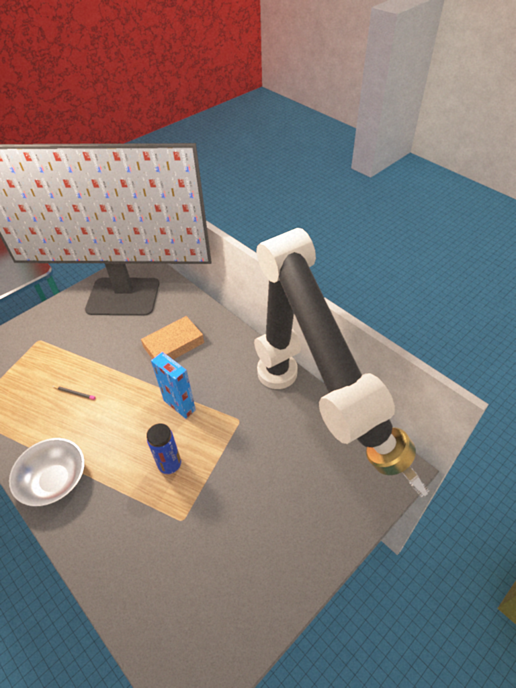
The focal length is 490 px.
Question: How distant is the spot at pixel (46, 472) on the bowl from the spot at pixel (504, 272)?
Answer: approx. 248.8 centimeters

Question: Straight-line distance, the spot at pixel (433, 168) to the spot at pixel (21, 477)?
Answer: approx. 320.8 centimeters

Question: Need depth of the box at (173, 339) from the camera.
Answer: approx. 143.8 centimeters

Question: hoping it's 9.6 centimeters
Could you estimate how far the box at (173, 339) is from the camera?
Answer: approx. 143.8 centimeters

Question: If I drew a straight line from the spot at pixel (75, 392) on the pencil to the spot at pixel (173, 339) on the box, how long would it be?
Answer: approx. 30.8 centimeters

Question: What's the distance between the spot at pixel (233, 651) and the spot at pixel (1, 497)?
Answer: approx. 137.3 centimeters

